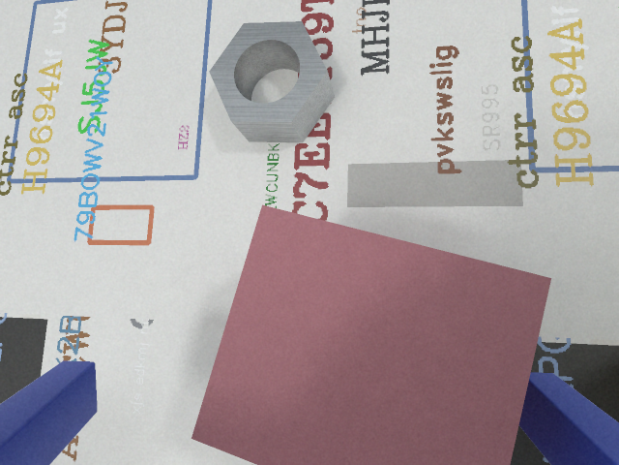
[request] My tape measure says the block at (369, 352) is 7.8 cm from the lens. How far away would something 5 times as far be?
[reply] It works out to 39 cm.
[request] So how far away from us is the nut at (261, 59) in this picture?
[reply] It's 14.5 cm away.
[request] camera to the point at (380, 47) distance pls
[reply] It's 14.7 cm away.
